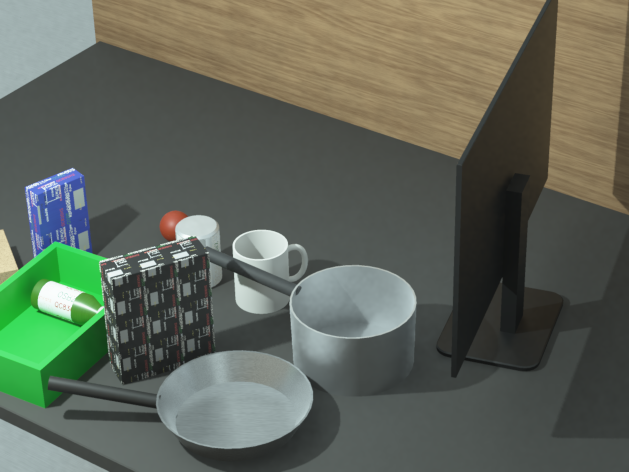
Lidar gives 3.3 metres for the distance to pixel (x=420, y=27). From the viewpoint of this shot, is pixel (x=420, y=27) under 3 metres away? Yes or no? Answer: No.
